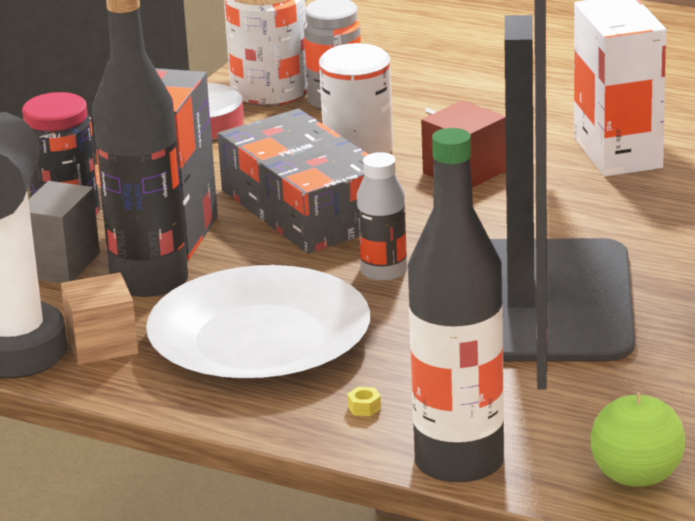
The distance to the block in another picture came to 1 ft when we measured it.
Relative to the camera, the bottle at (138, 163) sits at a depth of 7 ft.
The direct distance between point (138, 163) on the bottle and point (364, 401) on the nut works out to 1 ft.
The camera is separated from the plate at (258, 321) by 7 ft.
